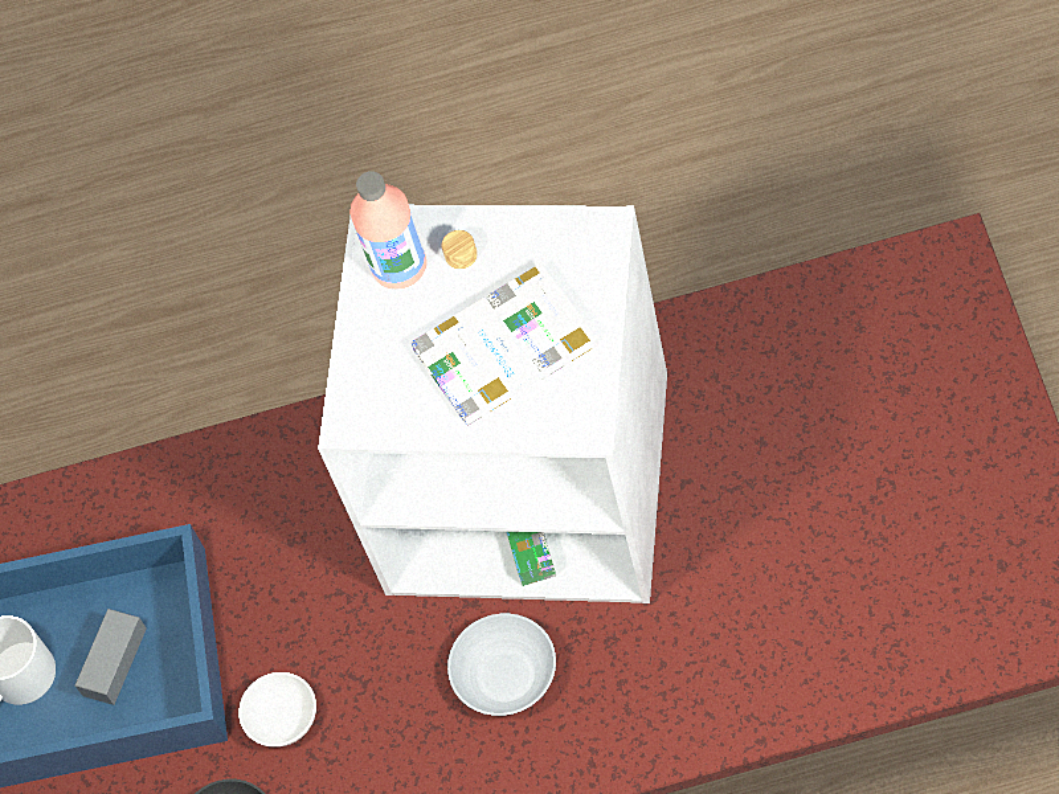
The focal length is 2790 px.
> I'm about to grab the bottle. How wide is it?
roughly 0.06 m
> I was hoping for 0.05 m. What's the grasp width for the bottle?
roughly 0.06 m
